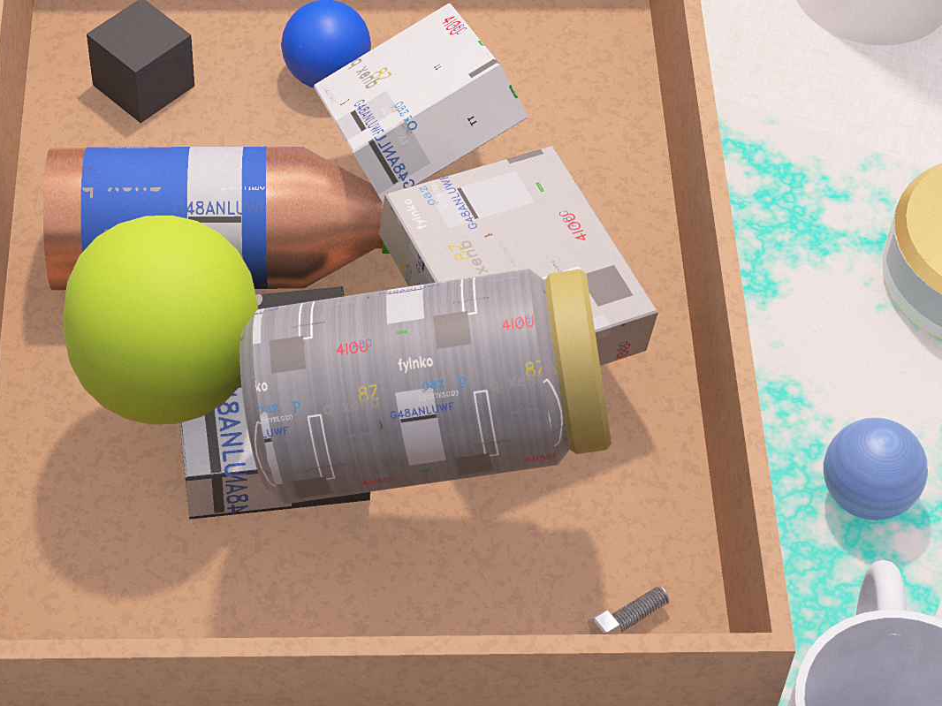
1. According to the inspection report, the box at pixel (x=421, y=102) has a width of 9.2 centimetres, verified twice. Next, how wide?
9.2 centimetres
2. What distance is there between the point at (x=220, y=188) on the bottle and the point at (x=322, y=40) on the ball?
about 15.7 centimetres
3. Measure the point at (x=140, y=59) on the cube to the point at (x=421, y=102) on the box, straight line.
about 20 centimetres
